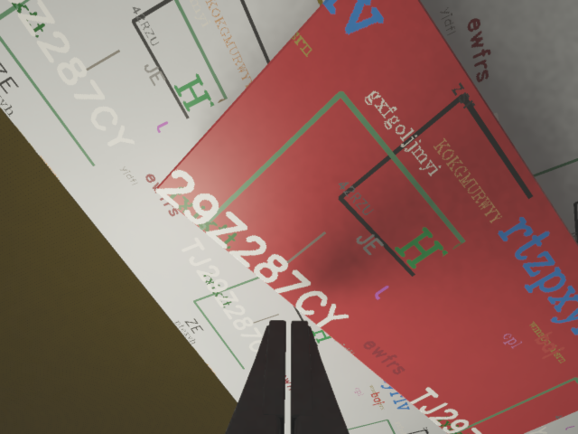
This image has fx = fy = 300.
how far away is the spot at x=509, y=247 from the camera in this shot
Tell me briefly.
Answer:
Maybe 13.1 cm.
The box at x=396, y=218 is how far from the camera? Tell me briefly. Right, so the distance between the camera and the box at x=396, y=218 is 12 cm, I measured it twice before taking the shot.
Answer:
The answer is 12 cm.
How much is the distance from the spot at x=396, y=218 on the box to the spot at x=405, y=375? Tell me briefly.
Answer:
9.3 cm
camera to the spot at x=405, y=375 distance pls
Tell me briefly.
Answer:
15.8 cm.
